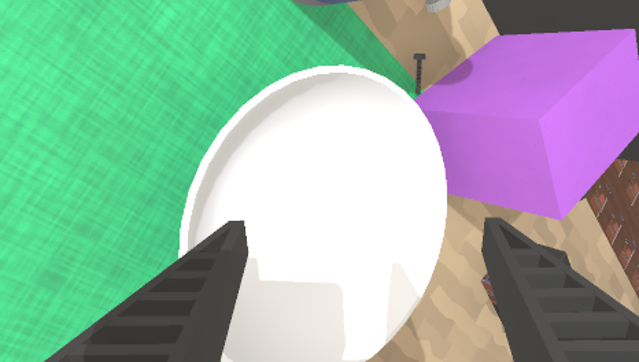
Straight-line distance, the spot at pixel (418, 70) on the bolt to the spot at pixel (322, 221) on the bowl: 10.6 cm.
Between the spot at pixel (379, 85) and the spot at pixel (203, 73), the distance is 8.1 cm.
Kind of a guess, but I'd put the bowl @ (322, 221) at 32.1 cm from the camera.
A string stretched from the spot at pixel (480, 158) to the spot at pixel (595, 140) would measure 6.1 cm.
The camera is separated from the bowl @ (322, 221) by 29.2 cm.
